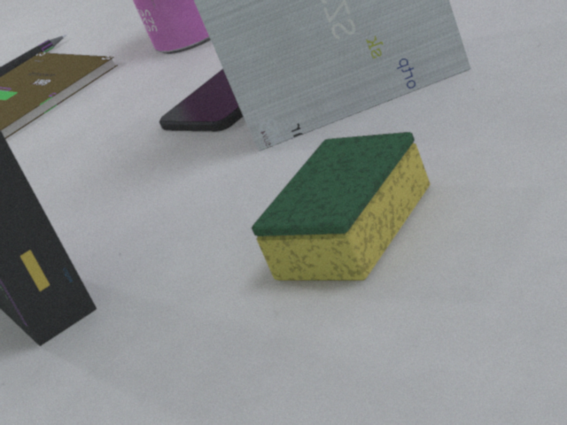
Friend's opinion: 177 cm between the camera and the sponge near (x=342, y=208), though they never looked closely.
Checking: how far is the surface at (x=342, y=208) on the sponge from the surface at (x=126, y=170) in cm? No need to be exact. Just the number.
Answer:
28
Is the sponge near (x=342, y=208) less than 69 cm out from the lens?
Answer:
Yes.
